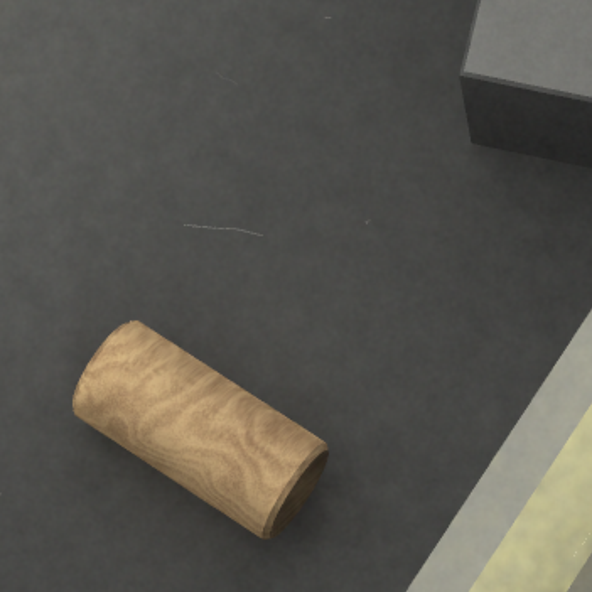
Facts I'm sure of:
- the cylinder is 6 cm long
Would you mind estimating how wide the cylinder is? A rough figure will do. 3 cm.
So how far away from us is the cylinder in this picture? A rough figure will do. 64 cm.
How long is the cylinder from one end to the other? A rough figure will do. 6 cm.
